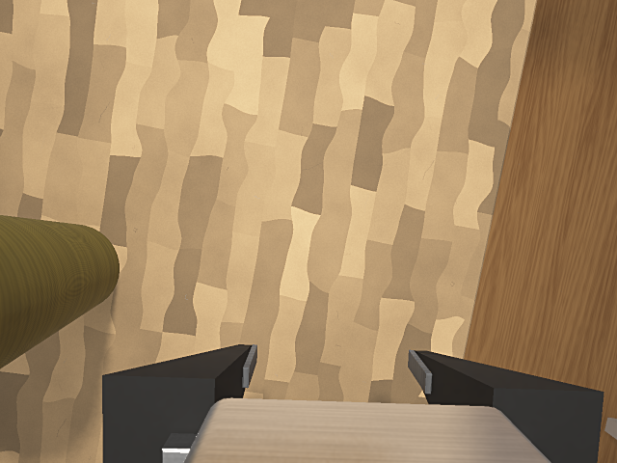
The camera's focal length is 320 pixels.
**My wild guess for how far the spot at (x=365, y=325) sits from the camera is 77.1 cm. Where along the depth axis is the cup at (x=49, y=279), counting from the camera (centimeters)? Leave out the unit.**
14.5

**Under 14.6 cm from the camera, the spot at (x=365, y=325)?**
No.

